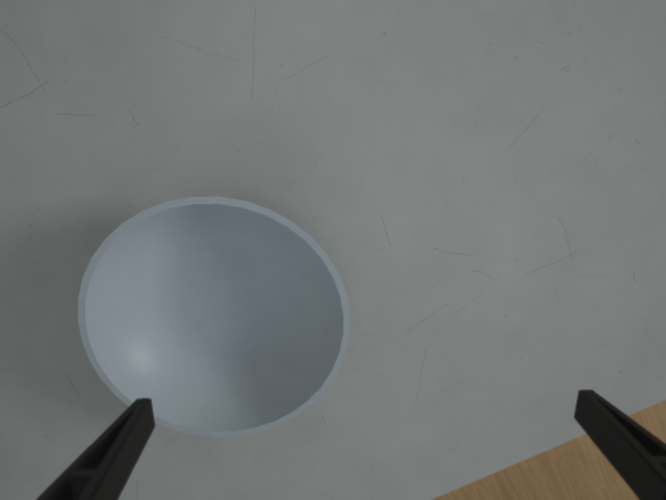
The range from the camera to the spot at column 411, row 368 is 25.6 cm.
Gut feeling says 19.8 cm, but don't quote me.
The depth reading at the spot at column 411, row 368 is 25.6 cm.
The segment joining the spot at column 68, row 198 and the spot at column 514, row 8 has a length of 21.6 cm.
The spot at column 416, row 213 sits 22.7 cm from the camera.
